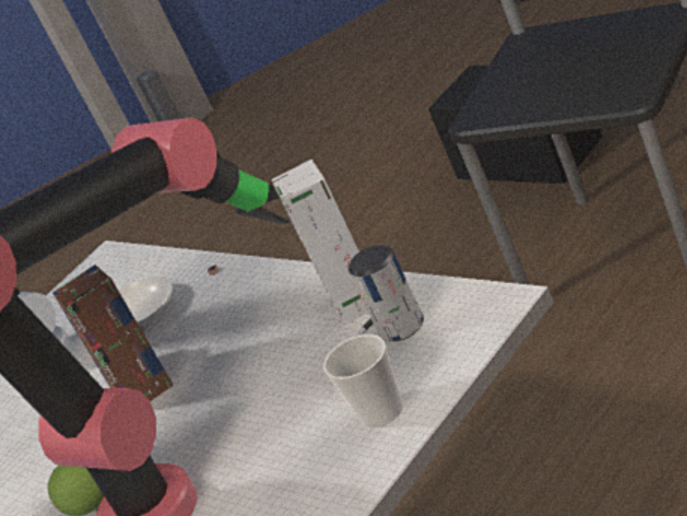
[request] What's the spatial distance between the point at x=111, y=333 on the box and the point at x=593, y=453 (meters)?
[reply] roughly 1.04 m
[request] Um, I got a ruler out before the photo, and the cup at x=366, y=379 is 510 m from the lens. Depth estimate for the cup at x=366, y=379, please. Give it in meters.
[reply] That 510 m doesn't fit this picture. I'd estimate 1.78 m.
